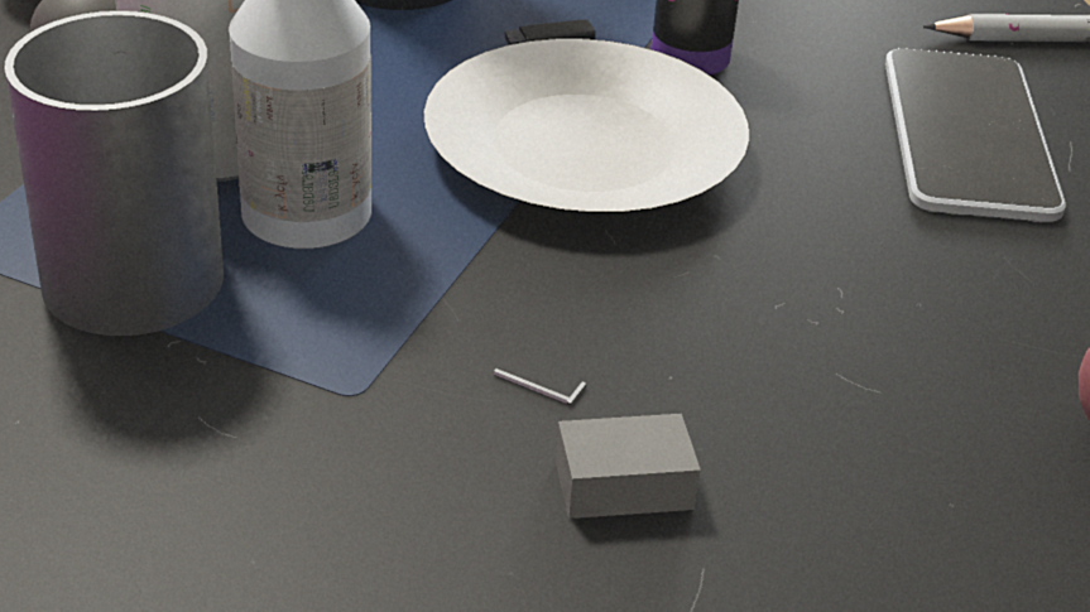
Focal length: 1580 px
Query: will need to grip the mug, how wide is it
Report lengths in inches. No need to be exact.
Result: Measured across, the mug comes to 3 inches.
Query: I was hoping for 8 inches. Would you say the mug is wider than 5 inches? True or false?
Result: false
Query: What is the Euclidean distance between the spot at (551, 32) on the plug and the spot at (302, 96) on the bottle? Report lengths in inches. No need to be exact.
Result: The direct distance between the spot at (551, 32) on the plug and the spot at (302, 96) on the bottle works out to 10 inches.
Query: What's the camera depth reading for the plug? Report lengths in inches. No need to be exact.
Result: Measured from the camera, the plug is 35 inches away.
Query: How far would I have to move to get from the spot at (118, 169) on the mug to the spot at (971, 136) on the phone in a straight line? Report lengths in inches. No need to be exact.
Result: The spot at (118, 169) on the mug and the spot at (971, 136) on the phone are 17 inches apart.
